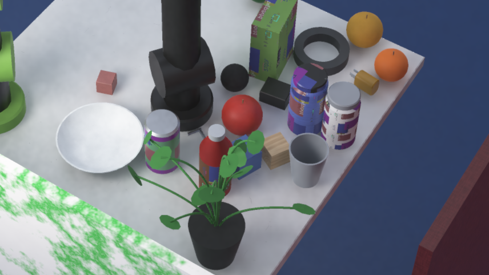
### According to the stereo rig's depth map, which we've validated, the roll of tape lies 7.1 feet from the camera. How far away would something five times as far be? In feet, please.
35.5 feet.

